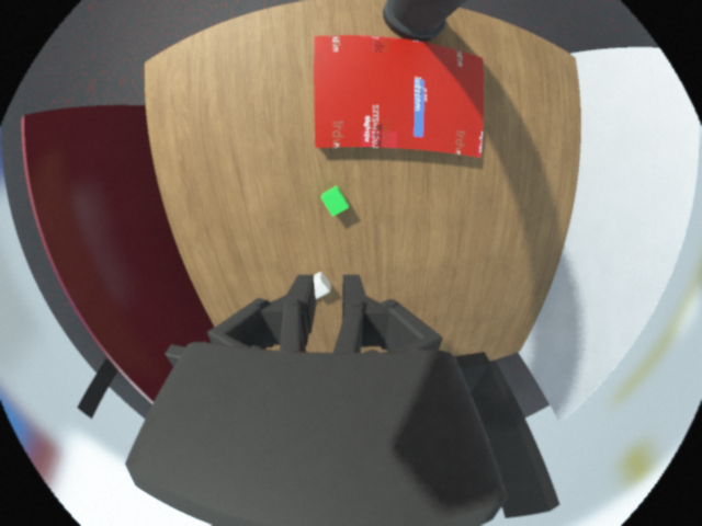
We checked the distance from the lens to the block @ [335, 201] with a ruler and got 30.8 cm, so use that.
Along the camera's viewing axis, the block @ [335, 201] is 30.8 cm out.
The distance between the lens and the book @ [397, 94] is 24.6 cm.
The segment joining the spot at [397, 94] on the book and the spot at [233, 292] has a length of 42.6 cm.
